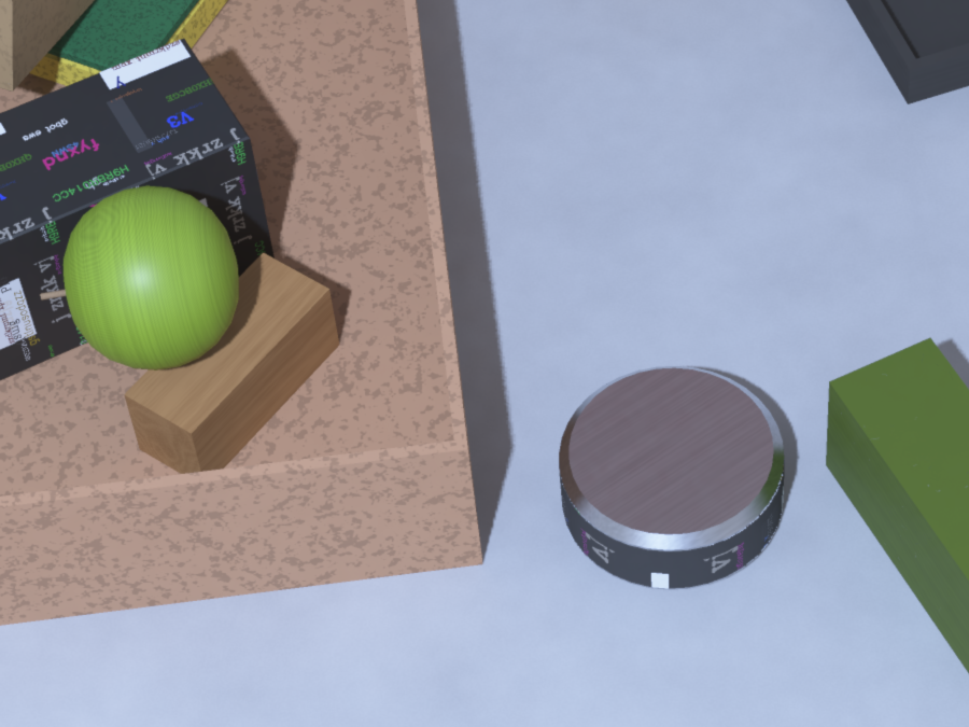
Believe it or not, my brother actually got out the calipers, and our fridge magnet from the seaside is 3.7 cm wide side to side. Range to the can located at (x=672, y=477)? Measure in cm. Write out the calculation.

True size ≈ 8.3 cm
Edge pixels: (560, 478), (783, 478)
Size in the image = 783 − 560 = 223 px
Focal length ≈ 2870 px
Depth = focal length × true size / size in the image = 2870 × 8.3 / 223 = 106.8 cm
